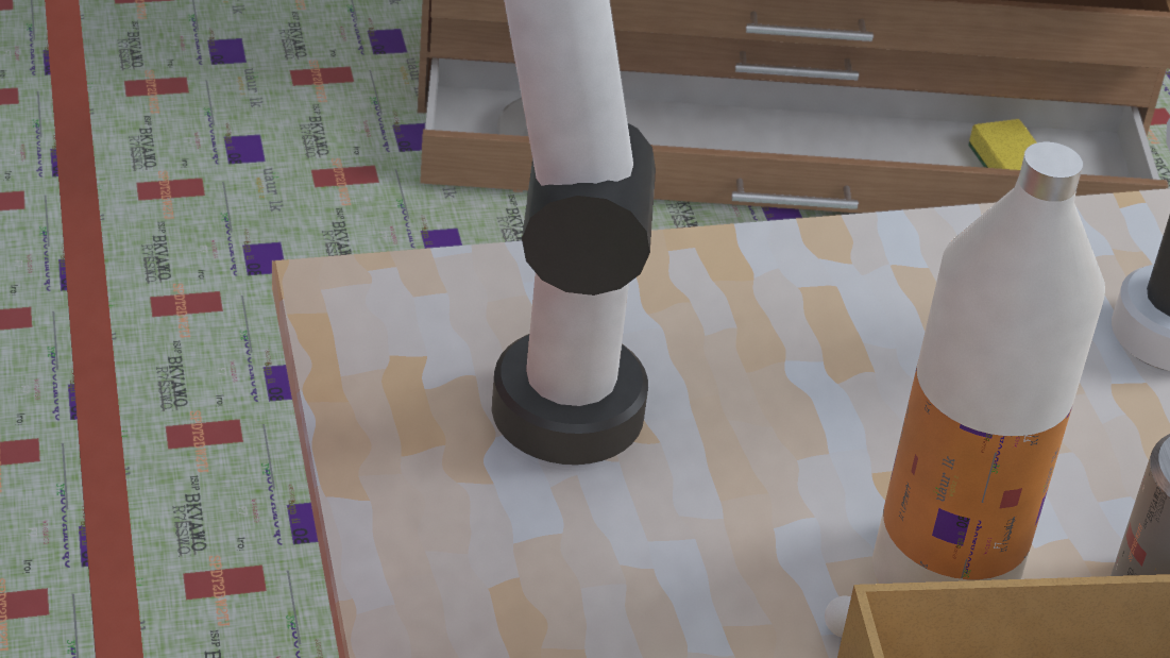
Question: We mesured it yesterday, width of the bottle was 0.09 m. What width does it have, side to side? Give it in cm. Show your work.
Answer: Real size ~ 9.0 cm (from the question)
There's nothing to calculate: the width is 9.0 cm.
